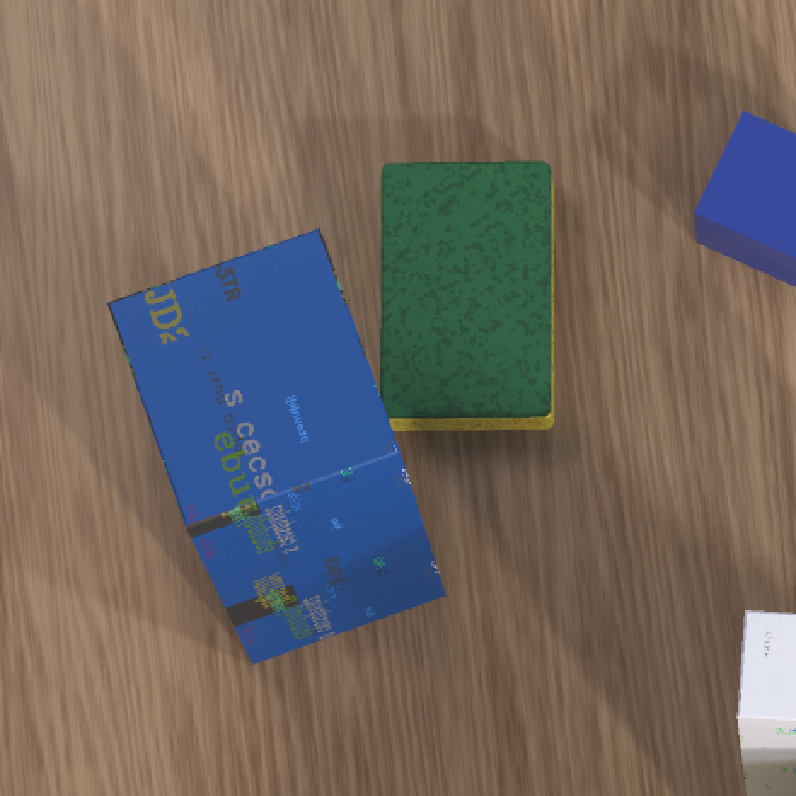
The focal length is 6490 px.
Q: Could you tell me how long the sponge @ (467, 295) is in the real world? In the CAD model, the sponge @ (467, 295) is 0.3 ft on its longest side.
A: 0.3 ft
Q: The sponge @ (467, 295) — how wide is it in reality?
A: 0.2 ft
